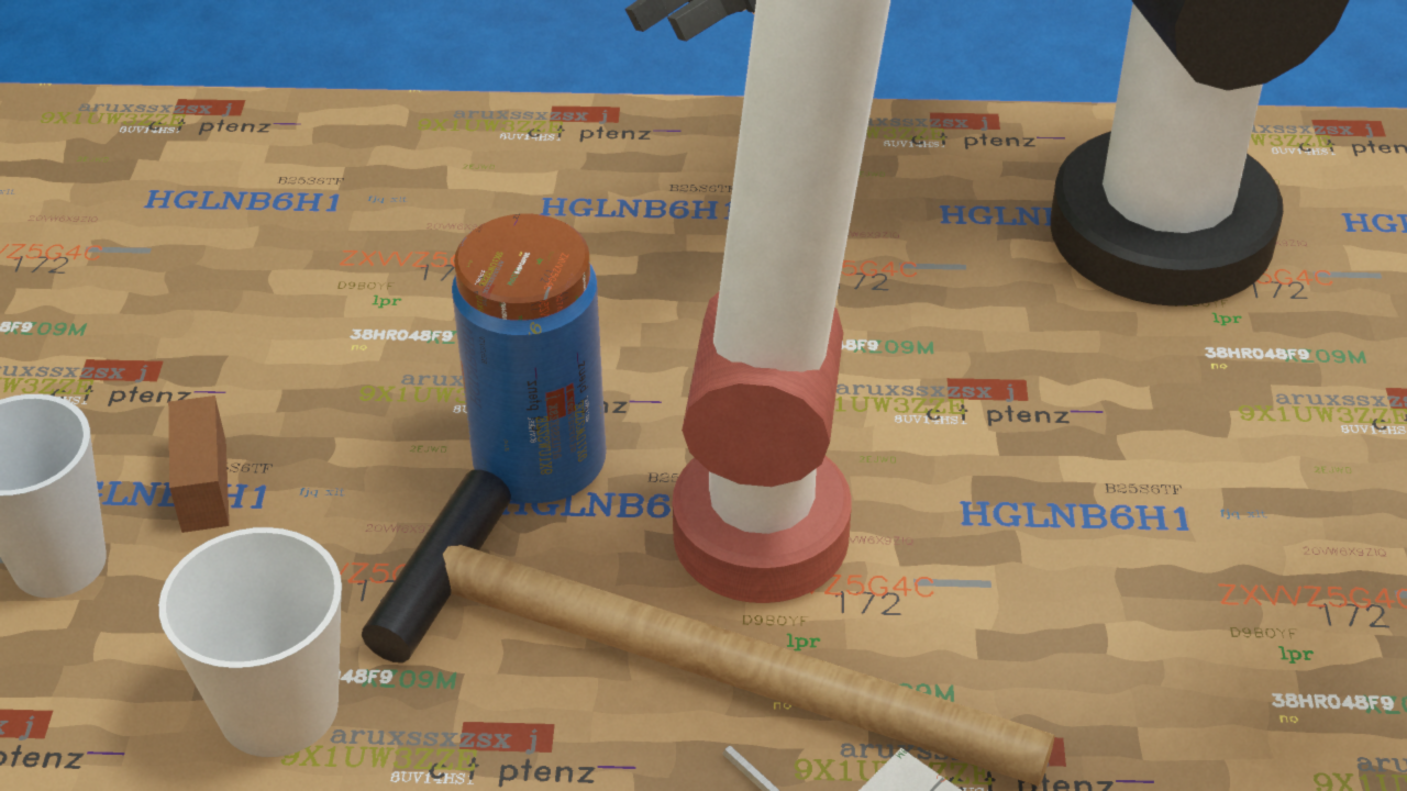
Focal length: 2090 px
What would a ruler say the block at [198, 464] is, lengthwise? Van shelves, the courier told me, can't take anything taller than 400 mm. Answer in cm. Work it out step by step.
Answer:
Depth ≈ 108.4 cm
Endpoints: (195, 397), (200, 530)
Size in pixels = √((200 - 195)² + (530 - 397)²) = 133 px
Real size = depth × size in pixels / focal length = 108.4 × 133 / 2090 = 6.9 cm
